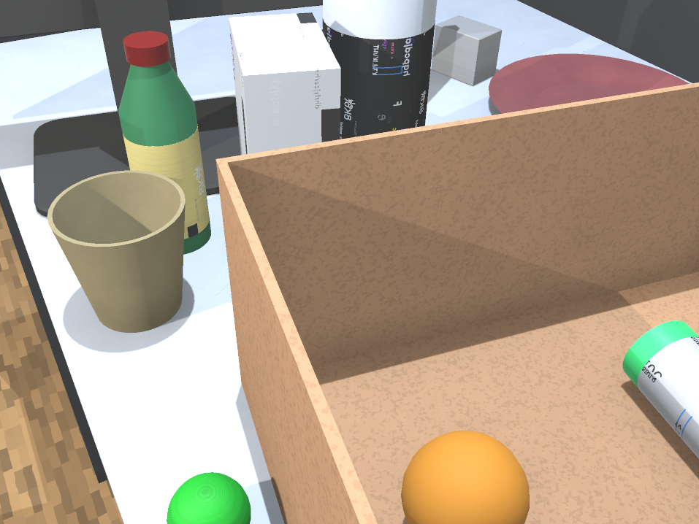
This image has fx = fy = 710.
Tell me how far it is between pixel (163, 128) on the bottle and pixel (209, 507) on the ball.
~266 millimetres.
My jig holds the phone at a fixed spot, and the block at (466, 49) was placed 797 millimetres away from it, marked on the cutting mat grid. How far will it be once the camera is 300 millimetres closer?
497 millimetres.
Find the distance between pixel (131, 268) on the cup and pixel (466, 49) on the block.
~503 millimetres.
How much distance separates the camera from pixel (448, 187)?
~415 millimetres.
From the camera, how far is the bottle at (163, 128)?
~495 millimetres.
